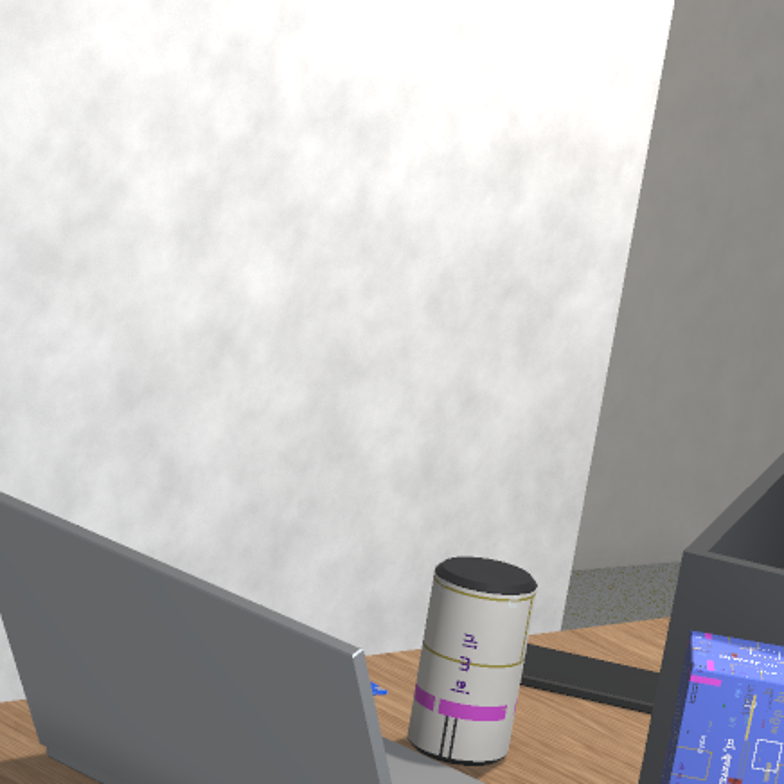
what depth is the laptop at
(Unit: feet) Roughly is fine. 6 ft
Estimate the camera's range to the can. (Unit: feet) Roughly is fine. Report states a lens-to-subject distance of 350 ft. I think there's been a mix-up: it looks like 6 ft, not 350 ft.
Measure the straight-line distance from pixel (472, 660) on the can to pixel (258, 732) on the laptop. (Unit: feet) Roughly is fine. 1 ft
